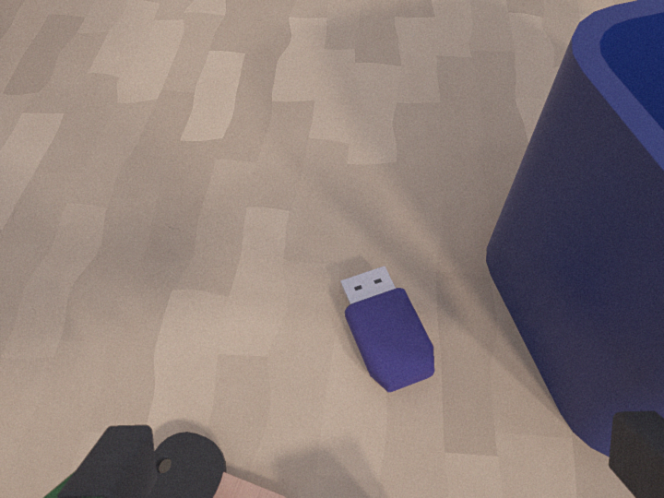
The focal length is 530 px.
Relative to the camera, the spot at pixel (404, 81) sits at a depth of 0.211 meters.
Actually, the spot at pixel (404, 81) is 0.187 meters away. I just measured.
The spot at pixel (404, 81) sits 0.187 meters from the camera.
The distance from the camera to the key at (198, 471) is 0.116 meters.
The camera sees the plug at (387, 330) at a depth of 0.128 meters.
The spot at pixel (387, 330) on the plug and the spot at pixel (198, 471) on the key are 0.053 meters apart.
